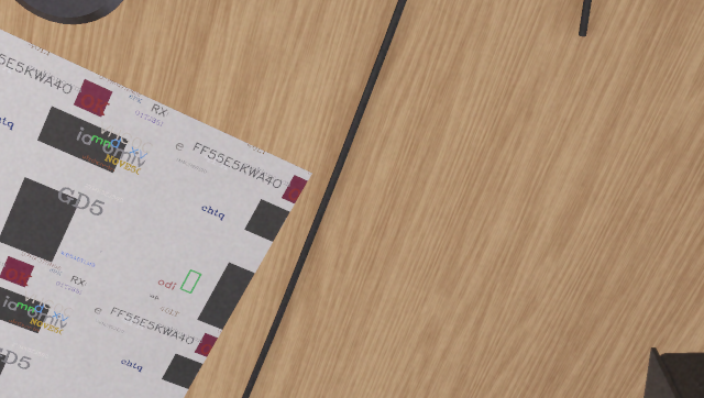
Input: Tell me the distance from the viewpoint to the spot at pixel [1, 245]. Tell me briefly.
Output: Close to 53.8 centimetres.
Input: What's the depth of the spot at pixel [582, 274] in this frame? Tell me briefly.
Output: The depth is 56 centimetres.
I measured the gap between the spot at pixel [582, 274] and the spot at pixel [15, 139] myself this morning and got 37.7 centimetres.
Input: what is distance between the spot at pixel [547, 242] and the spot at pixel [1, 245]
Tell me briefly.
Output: Straight line: 35.6 centimetres.
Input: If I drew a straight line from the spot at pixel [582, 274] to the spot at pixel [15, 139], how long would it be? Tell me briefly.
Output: It comes to 37.7 centimetres.
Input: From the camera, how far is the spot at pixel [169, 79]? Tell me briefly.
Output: It's 51.6 centimetres away.
